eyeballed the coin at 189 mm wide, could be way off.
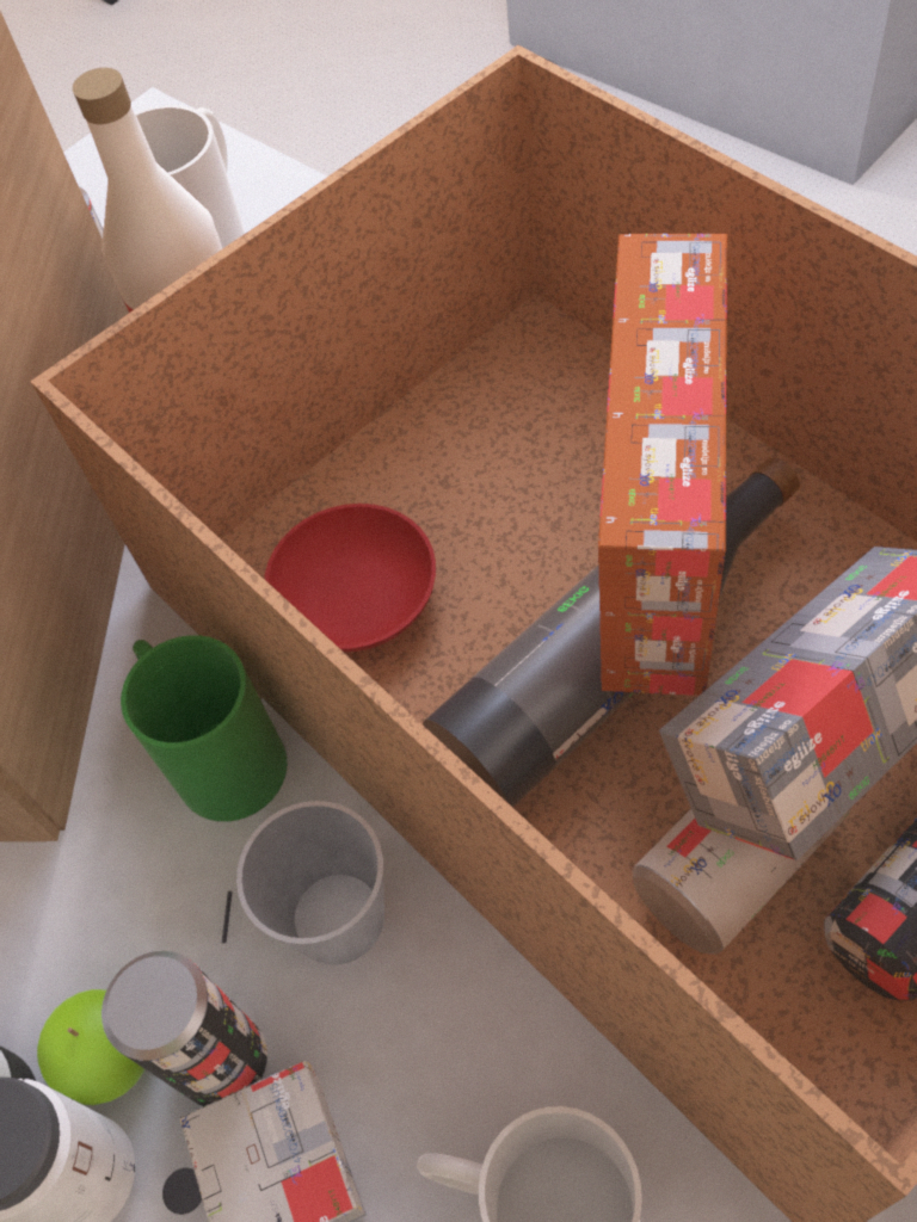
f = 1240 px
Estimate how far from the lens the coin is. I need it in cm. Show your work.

Real size ≈ 2.0 cm
Edge pixels: (163, 1196), (198, 1186)
Size in the image = √((198 - 163)² + (1196 - 1186)²) = 36 px
Distance = focal length × real size / size in the image = 1240 × 2.0 / 36 = 68.9 cm
